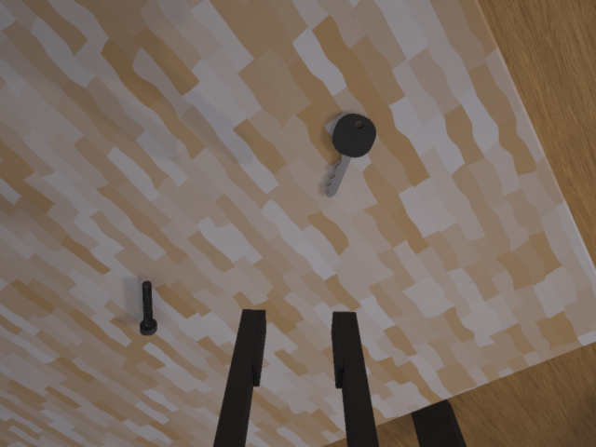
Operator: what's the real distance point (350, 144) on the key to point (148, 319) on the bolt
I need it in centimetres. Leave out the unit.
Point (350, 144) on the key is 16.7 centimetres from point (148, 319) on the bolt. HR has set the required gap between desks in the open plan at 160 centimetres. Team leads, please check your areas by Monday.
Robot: 16.7
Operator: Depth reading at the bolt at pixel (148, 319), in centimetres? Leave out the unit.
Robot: 22.8
